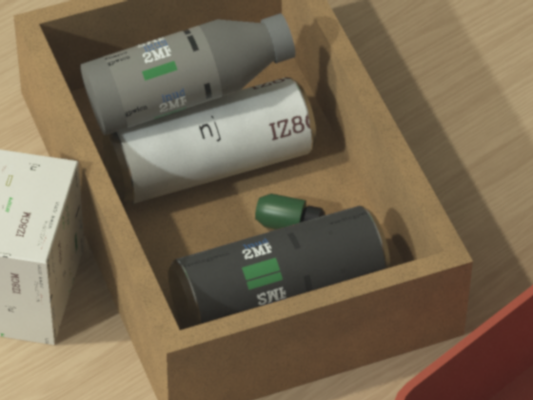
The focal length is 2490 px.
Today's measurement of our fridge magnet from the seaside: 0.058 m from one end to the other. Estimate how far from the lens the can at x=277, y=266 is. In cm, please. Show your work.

Physical size ≈ 13.9 cm
Edges: (171, 296), (383, 234)
Size in the image = sqrt((383 - 171)^2 + (296 - 234)^2) = 221 px
Depth = focal length * physical size / size in the image = 2490 * 13.9 / 221 = 156.6 cm
